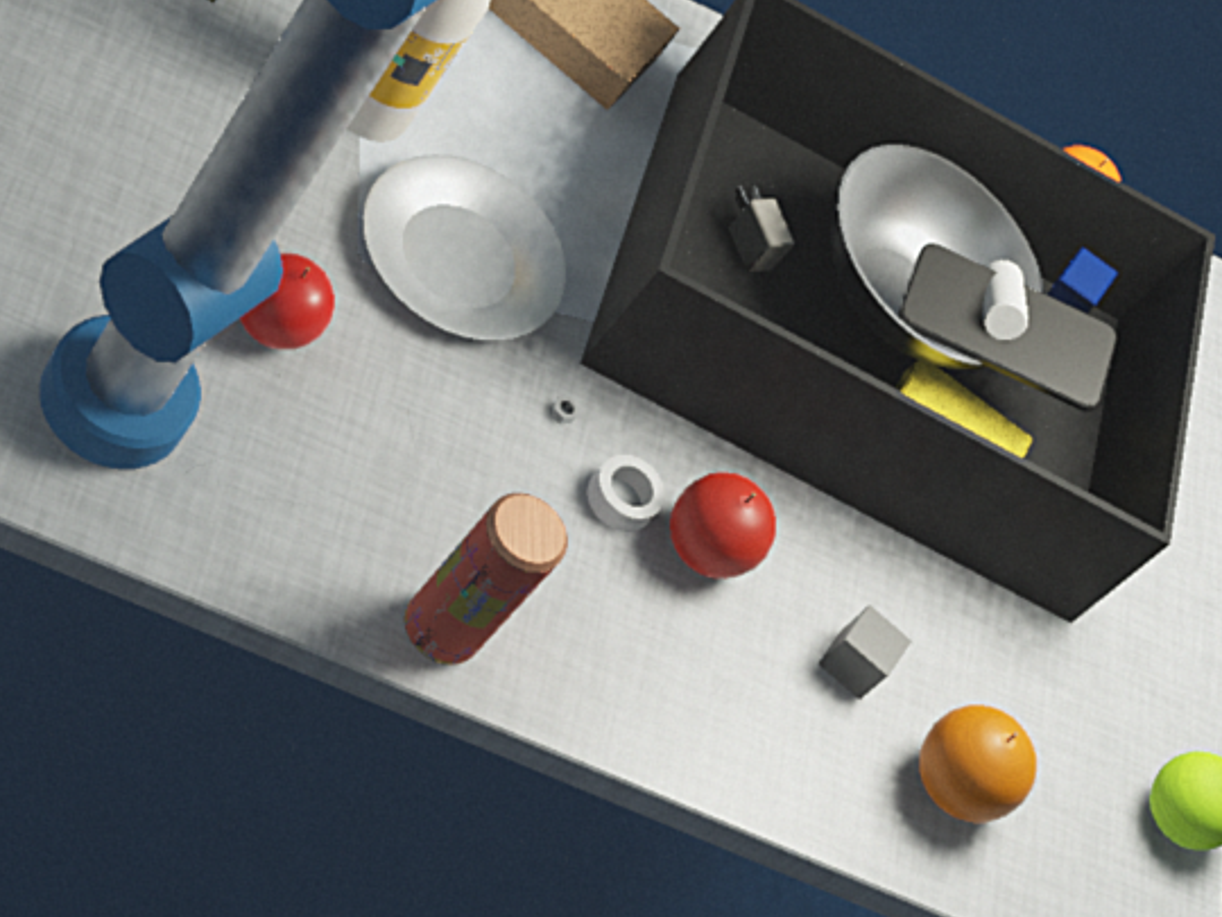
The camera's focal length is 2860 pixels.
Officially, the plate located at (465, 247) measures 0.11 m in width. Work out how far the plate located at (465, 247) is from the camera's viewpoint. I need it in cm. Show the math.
Real span = 11.0 cm (as stated)
Edges: (367, 198), (561, 295)
Span in the image = sqrt((561 - 367)^2 + (295 - 198)^2) = 217 px
Distance from the camera = focal length * real span / span in the image = 2860 * 11.0 / 217 = 145.0 cm
